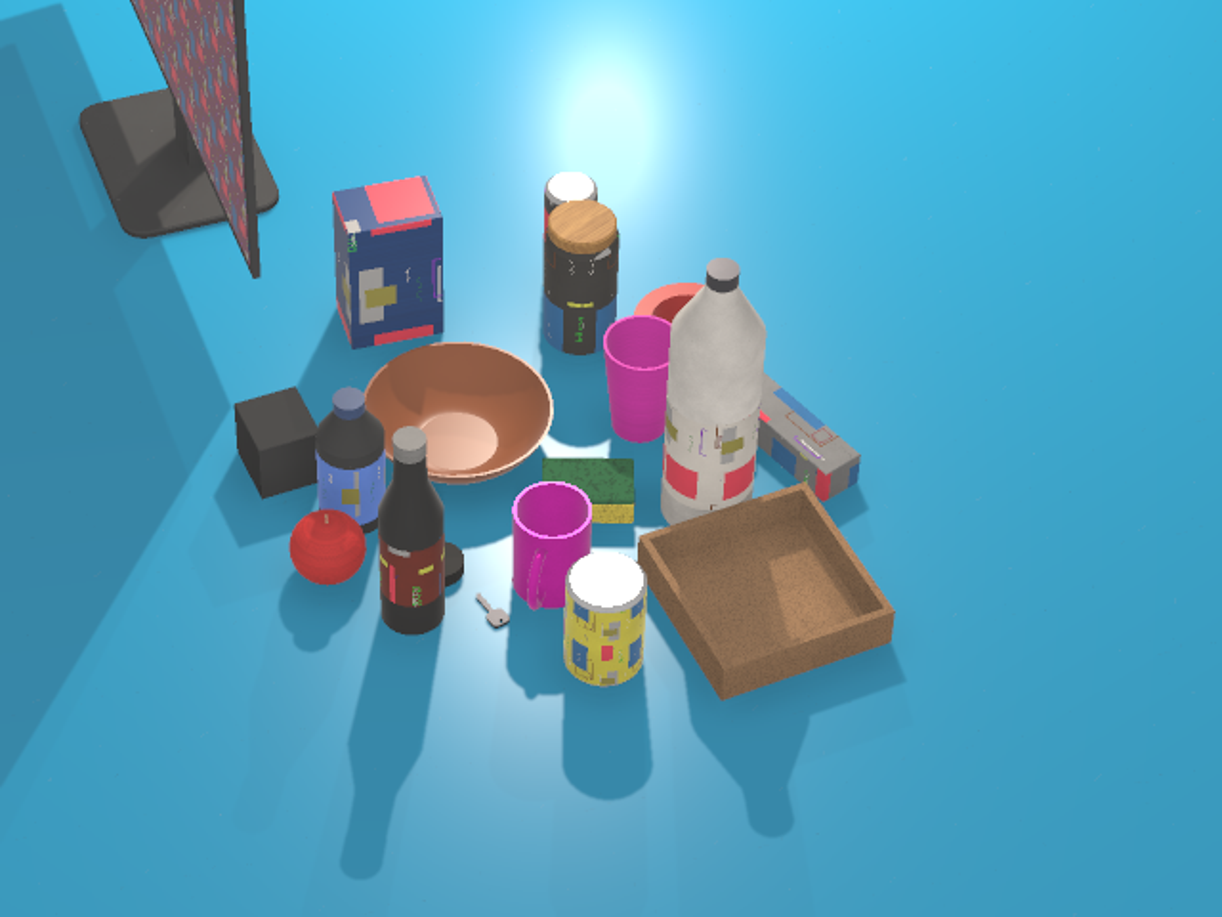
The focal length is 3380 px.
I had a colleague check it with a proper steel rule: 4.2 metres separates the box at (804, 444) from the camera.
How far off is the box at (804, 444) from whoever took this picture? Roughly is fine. The depth is 4.2 metres.
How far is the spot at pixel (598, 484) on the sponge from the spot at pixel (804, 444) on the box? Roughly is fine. It comes to 0.3 metres.
